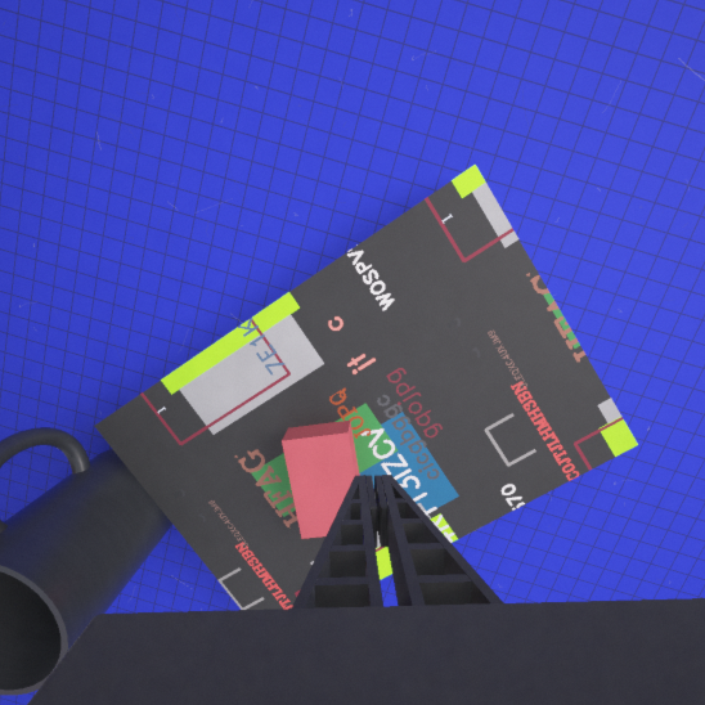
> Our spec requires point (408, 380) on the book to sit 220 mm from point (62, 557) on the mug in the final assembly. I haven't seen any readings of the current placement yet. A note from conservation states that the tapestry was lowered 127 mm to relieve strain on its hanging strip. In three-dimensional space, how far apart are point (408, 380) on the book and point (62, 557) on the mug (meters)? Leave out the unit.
0.181
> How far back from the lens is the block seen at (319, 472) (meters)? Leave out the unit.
0.231
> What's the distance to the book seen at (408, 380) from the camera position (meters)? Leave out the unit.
0.236
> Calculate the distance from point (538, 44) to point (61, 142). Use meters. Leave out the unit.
0.262
